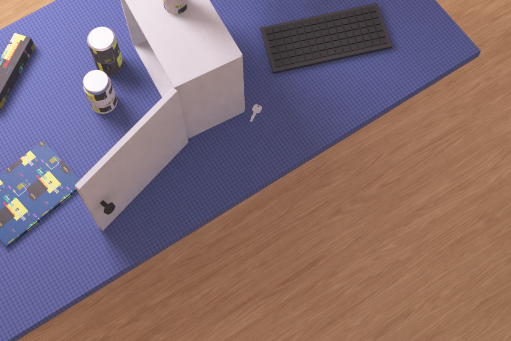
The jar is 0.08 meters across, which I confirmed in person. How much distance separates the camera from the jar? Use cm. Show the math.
Physical size = 8.0 cm (from the question)
Opposite edges: (87, 97), (112, 86)
Size in the image = sqrt((112 - 87)**2 + (97 - 86)**2) = 27 px
Focal length ~ 800 px
Distance = focal length * physical size / size in the image = 800 * 8.0 / 27 = 237.0 cm
